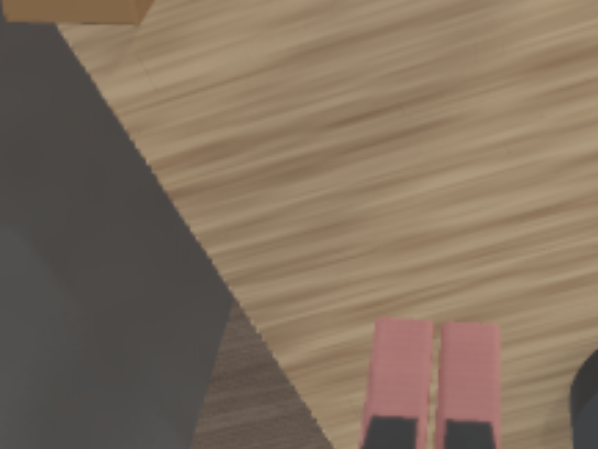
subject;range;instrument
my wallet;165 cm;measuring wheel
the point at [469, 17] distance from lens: 37 cm.
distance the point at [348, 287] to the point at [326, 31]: 13 cm.
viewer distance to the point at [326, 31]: 38 cm.
